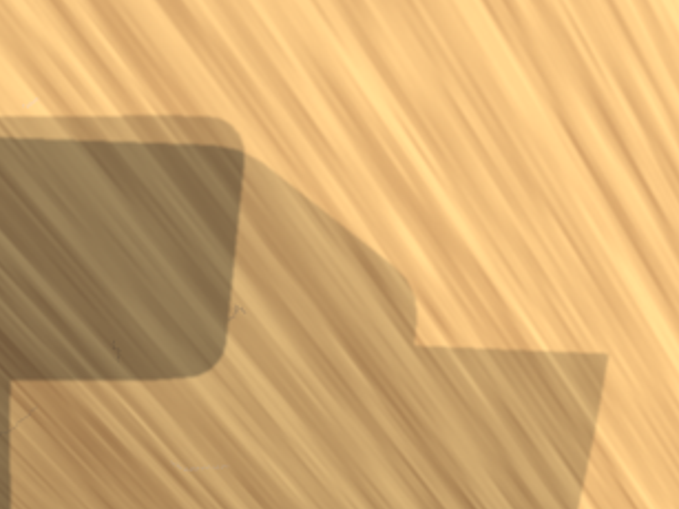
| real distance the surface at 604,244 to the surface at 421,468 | 44 mm. |
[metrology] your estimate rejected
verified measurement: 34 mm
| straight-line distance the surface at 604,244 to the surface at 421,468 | 34 mm. |
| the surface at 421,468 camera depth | 94 mm. |
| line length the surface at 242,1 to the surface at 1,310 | 44 mm. |
